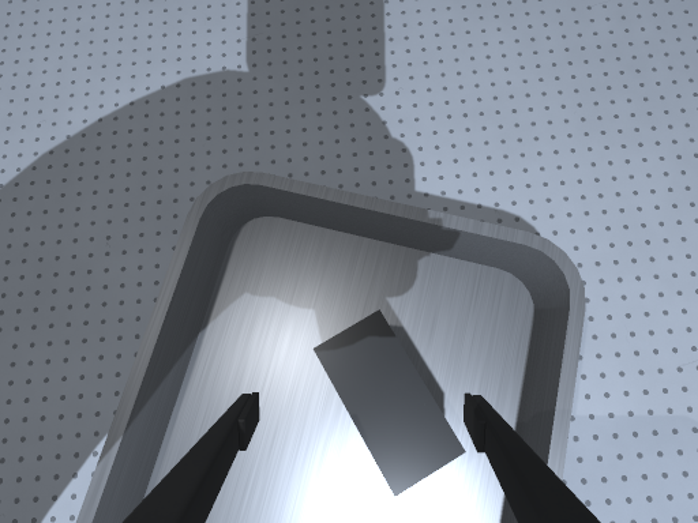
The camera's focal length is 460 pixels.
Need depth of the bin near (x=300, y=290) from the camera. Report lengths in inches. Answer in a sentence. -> Seen from the camera, the bin near (x=300, y=290) lies at a depth of 12.2 in.
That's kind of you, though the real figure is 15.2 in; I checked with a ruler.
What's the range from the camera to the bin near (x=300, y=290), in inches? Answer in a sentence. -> The depth of the bin near (x=300, y=290) is 15.2 in.
